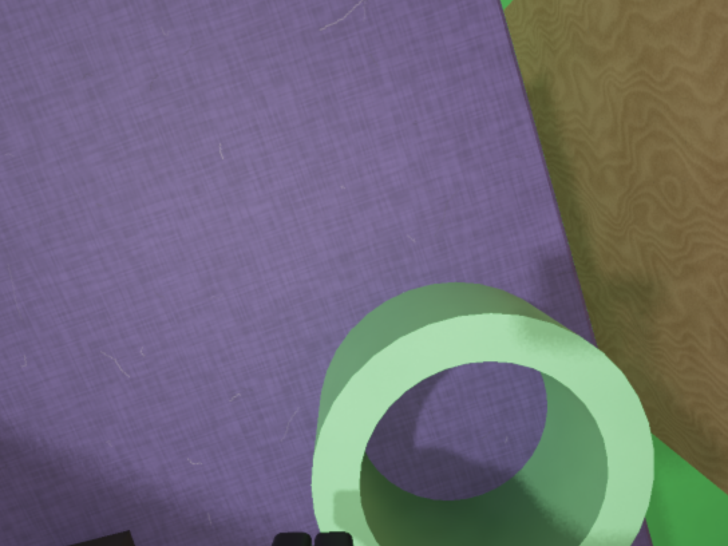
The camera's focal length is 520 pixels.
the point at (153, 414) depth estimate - 200 millimeters
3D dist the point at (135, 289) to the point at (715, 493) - 1291 millimeters
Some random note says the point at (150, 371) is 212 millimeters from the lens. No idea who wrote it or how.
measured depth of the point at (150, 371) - 197 millimeters
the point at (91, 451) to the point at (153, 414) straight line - 29 millimeters
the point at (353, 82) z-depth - 182 millimeters
